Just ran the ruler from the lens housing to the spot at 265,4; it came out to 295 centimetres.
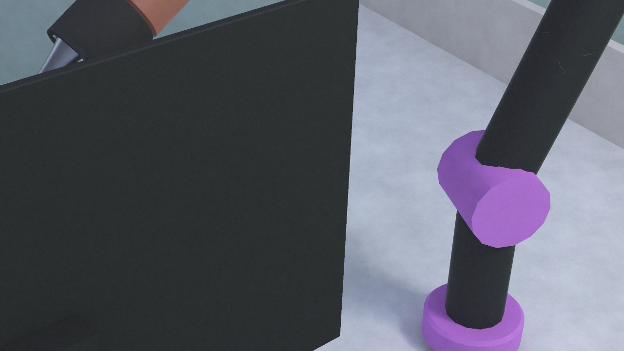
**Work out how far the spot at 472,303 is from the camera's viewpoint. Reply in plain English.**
105 centimetres.

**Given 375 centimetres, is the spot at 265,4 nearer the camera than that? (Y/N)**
Y

